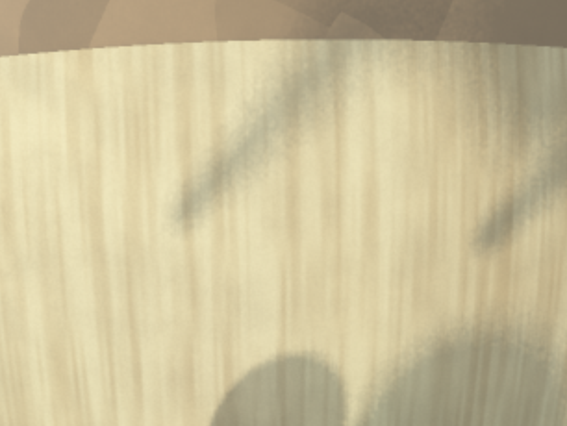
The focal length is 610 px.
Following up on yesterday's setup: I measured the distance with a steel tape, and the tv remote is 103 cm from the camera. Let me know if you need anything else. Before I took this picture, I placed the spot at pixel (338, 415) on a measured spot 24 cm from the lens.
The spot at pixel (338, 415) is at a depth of 24 cm.
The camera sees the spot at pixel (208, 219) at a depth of 22.7 cm.
